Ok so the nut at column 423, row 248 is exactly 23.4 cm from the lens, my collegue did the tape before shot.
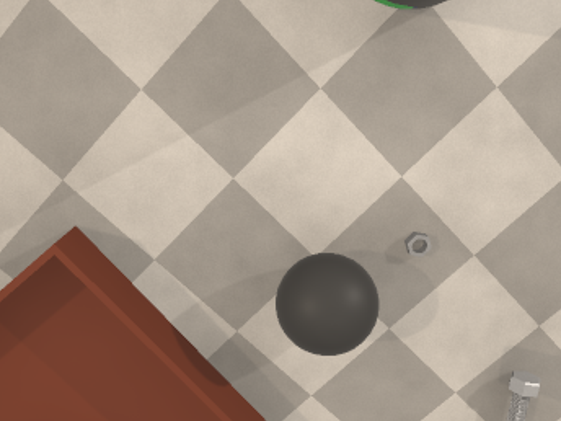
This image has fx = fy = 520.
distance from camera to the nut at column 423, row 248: 23.4 cm
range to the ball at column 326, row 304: 19.6 cm
